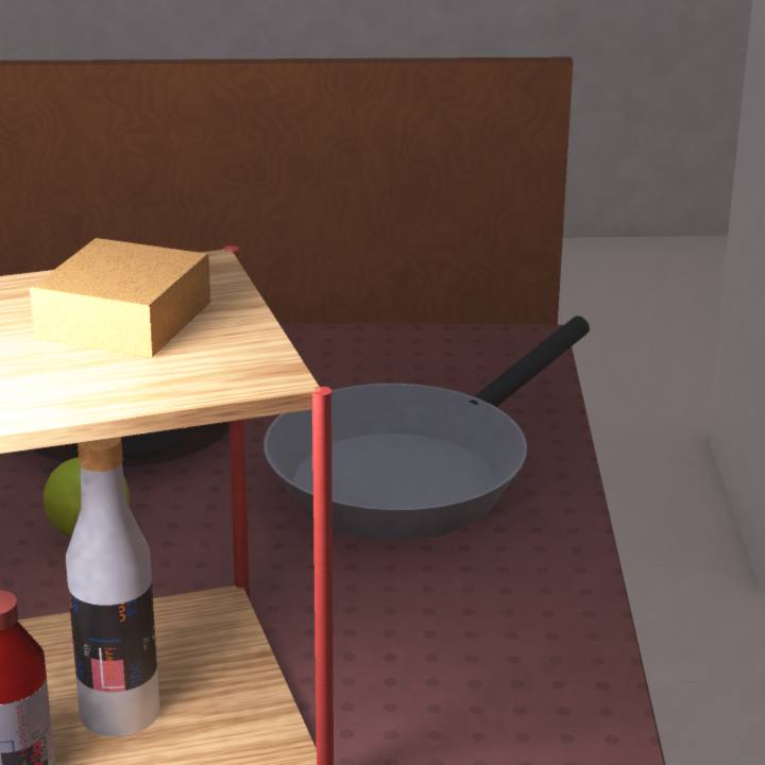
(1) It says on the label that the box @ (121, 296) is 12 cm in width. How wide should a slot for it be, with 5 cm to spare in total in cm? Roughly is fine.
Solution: 17 cm
